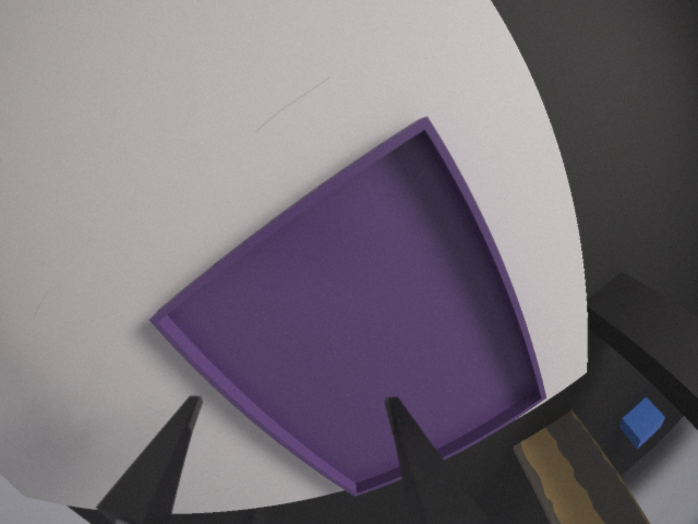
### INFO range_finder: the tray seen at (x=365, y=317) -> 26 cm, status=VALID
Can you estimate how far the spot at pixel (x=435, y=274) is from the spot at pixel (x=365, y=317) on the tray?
6.8 cm.

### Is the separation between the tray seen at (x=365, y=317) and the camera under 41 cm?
Yes.

